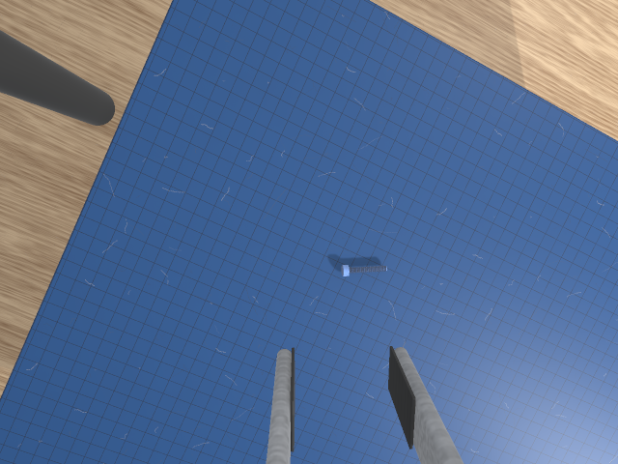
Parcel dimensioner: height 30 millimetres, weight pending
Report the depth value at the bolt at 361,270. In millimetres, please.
409

